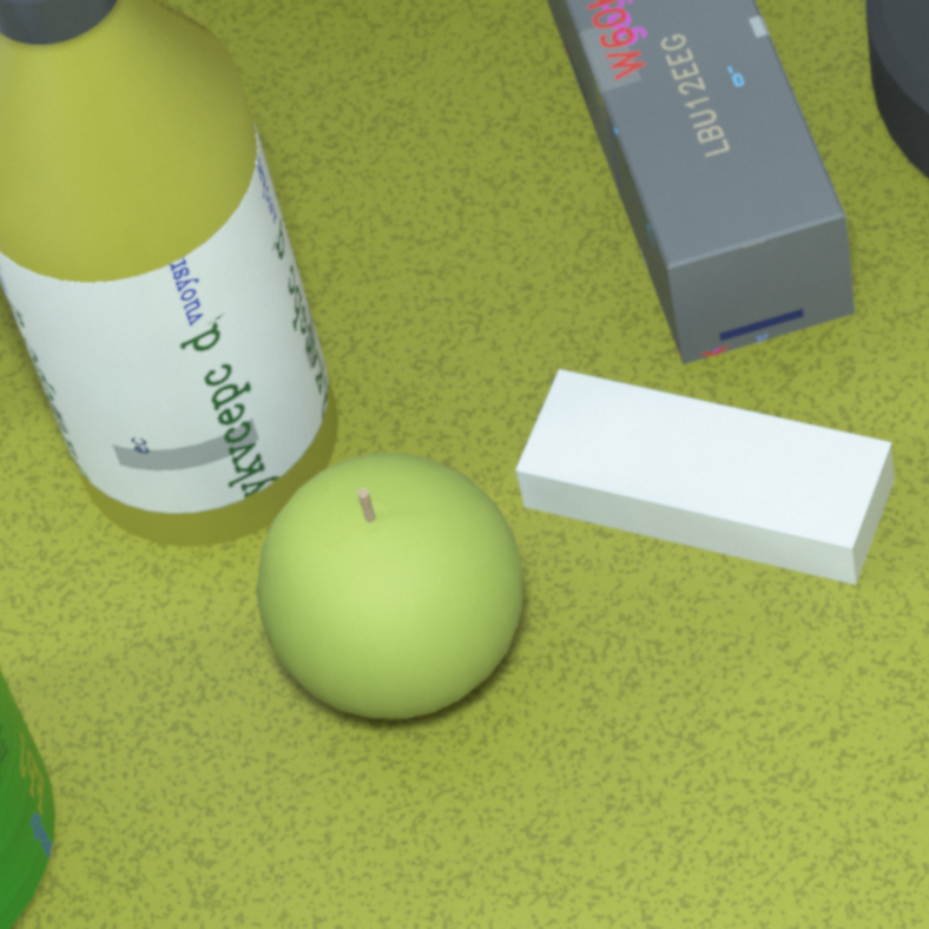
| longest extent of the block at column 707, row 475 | 8.5 centimetres |
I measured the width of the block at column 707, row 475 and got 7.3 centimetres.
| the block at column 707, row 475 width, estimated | 7.3 centimetres |
